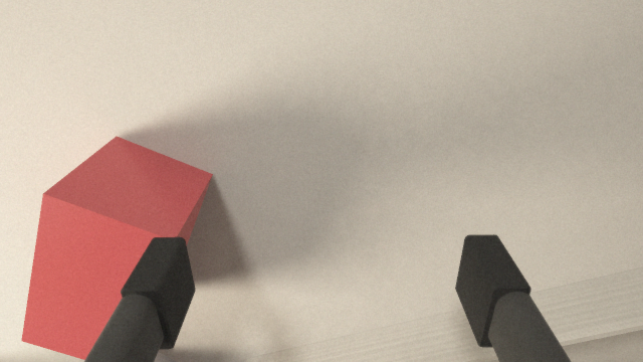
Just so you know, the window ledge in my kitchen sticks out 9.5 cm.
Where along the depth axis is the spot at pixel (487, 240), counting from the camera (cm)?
11.9 cm
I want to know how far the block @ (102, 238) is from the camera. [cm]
13 cm
